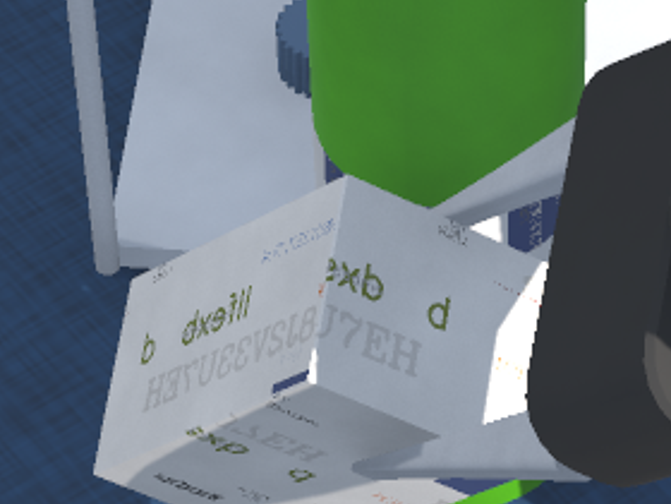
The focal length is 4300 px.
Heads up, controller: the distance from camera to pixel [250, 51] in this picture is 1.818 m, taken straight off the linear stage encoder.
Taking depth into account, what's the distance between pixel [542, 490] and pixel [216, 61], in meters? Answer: Straight line: 0.259 m.
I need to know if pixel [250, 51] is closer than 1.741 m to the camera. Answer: no
